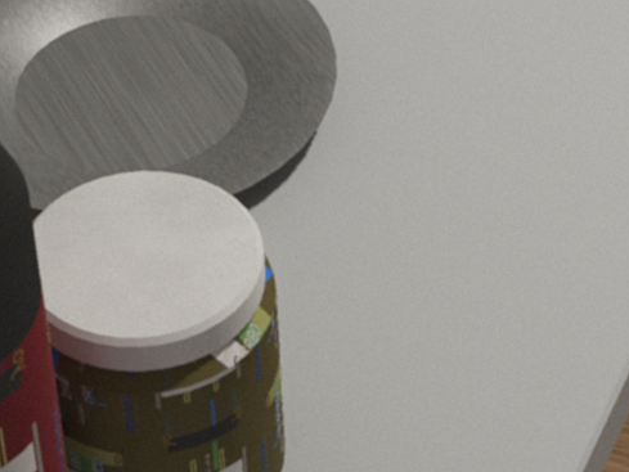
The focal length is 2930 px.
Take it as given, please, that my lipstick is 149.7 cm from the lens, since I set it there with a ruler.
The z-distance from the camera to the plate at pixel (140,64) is 113.7 cm.
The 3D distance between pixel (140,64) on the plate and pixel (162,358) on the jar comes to 25.6 cm.
